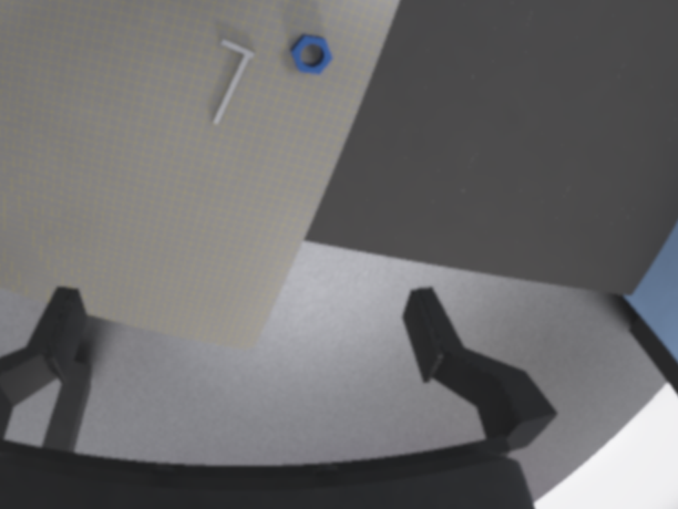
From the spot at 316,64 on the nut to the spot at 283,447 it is 240.9 cm.
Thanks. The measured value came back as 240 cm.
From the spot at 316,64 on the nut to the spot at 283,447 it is 240 cm.
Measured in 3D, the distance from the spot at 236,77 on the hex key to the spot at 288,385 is 183.2 cm.
